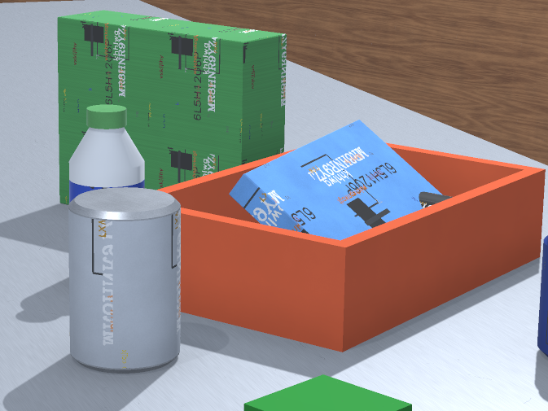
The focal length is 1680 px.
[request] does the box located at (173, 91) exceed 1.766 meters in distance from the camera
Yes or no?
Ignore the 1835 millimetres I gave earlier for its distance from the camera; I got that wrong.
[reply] no
